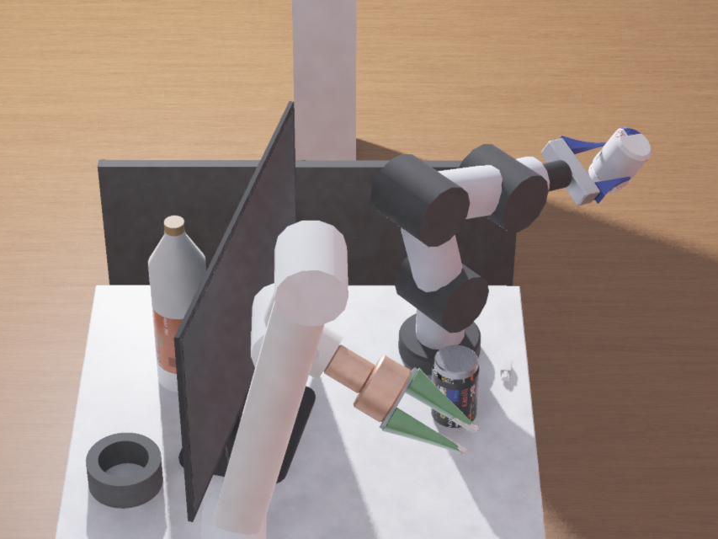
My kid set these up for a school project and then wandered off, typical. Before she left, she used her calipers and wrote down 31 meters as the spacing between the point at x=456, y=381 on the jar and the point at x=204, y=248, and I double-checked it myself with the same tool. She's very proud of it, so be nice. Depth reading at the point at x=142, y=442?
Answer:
It's 2.91 meters away.
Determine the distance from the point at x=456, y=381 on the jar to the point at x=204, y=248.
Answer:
31 meters can't be right. It looks like about 0.72 meters.
